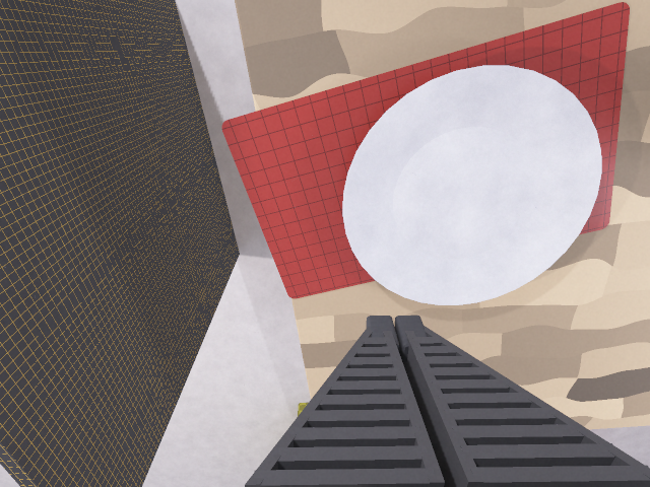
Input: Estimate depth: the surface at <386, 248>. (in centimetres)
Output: 42.8 cm
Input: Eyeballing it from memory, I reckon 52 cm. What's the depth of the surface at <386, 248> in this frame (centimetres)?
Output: 42.8 cm
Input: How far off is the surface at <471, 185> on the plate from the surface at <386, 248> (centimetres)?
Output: 11.5 cm
